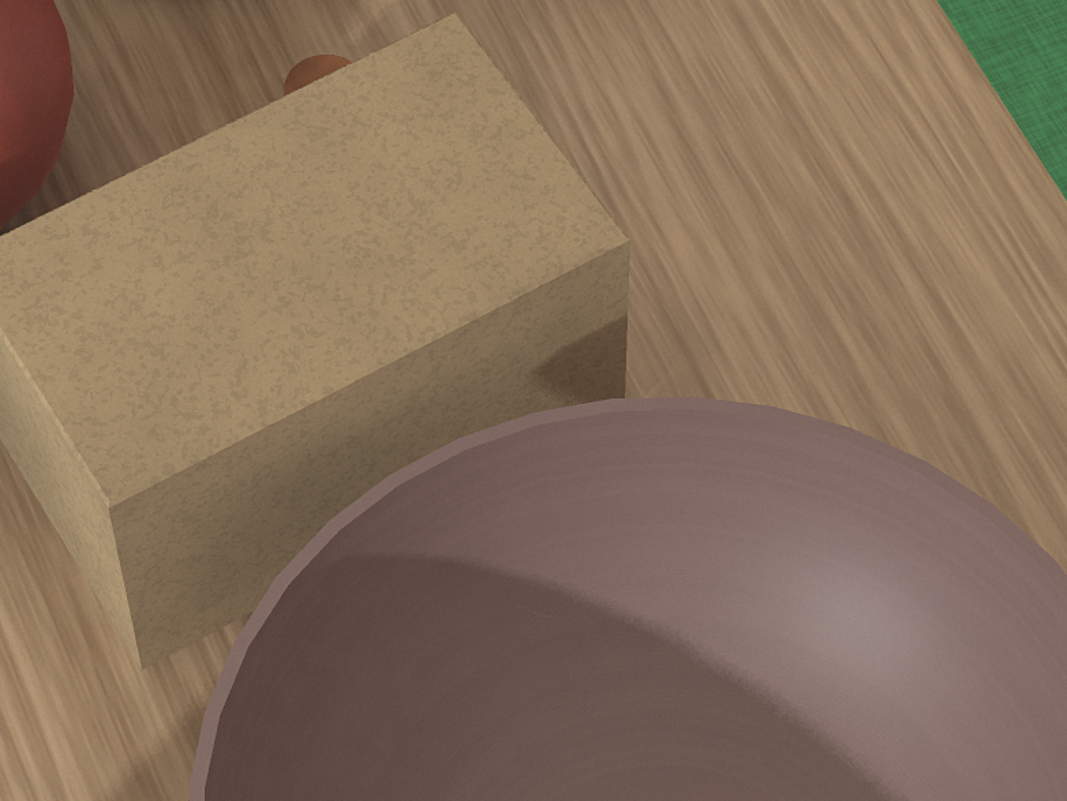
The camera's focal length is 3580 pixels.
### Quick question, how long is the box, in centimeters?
About 13.5 cm.

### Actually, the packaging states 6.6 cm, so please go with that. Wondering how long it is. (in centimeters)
6.6 cm.

